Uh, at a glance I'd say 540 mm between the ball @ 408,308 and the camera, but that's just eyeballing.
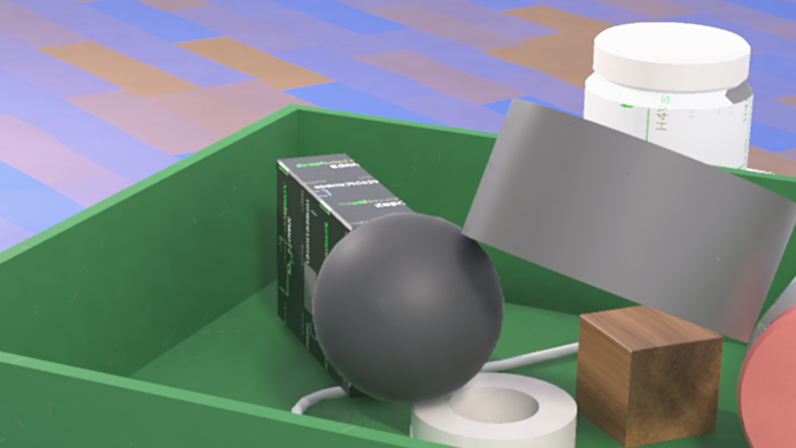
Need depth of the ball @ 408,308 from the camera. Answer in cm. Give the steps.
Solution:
Real size ≈ 6.5 cm
Endpoints: (313, 307), (502, 307)
Size in pixels = 502 - 313 = 189 px
Focal length ≈ 2050 px
Depth = focal length * real size / size in pixels = 2050 * 6.5 / 189 = 70.5 cm
